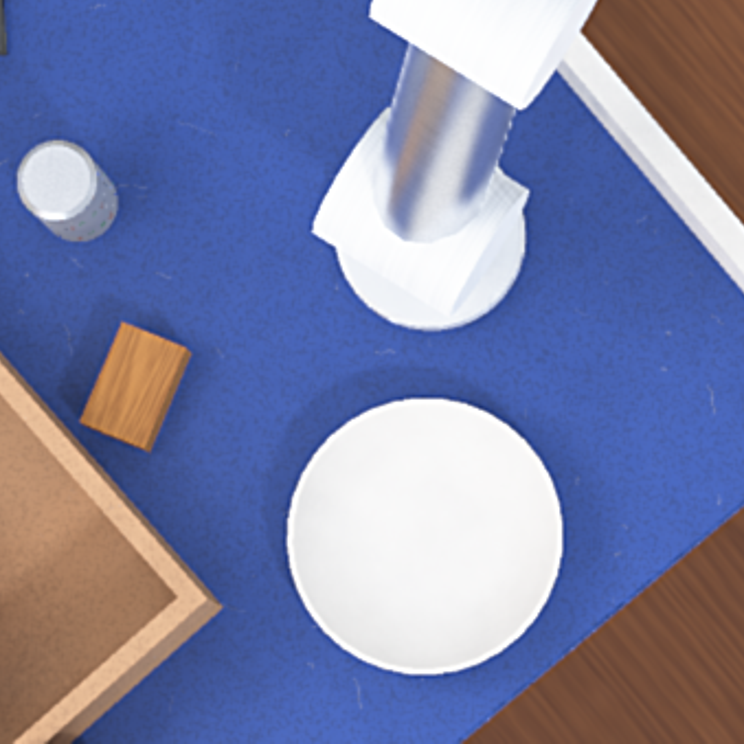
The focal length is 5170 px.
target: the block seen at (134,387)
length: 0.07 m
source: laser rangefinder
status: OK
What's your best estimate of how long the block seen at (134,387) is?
0.07 m
